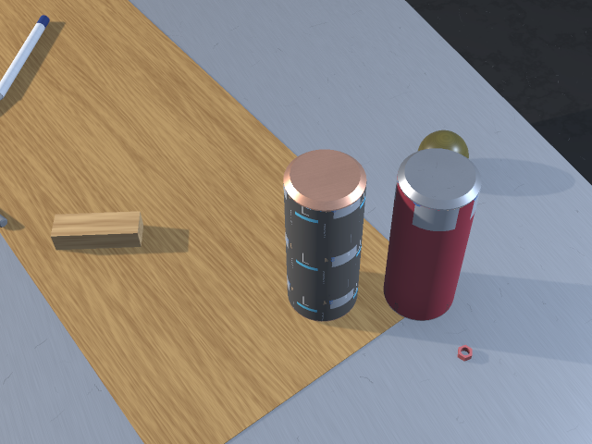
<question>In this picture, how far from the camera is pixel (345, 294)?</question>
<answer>57.1 cm</answer>
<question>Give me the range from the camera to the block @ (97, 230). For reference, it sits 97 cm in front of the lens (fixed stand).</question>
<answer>97 cm</answer>
